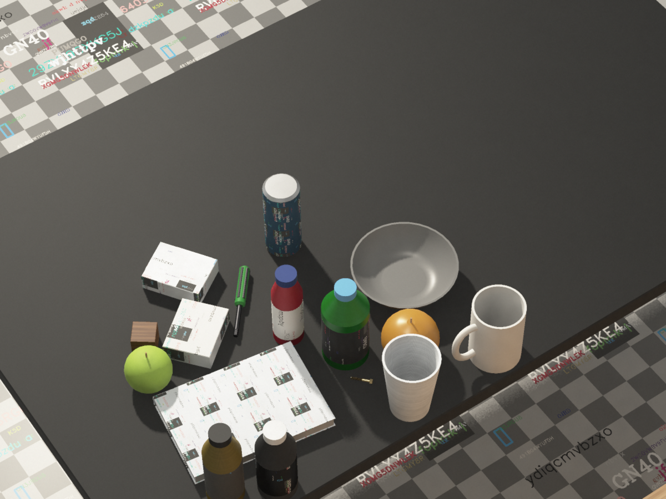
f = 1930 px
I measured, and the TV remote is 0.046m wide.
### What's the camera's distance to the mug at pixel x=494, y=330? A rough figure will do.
about 2.6m

